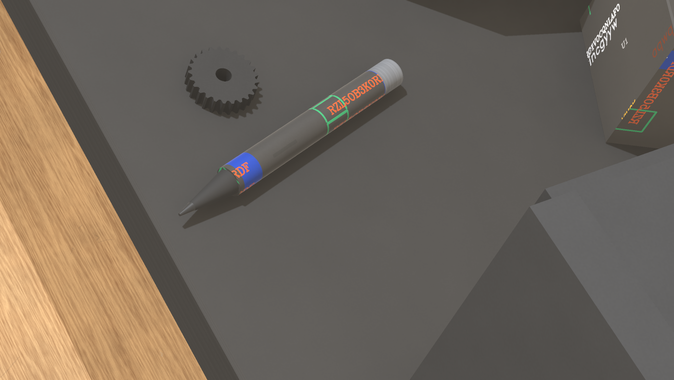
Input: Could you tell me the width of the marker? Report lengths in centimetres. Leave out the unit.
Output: 1.3
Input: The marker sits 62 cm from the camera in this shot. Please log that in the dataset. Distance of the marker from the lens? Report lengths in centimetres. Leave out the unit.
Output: 62
